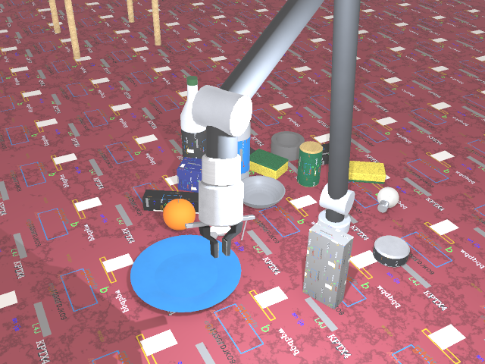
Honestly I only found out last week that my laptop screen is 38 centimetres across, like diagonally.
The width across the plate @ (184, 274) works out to 25.4 centimetres.
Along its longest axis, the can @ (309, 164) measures 13.2 centimetres.
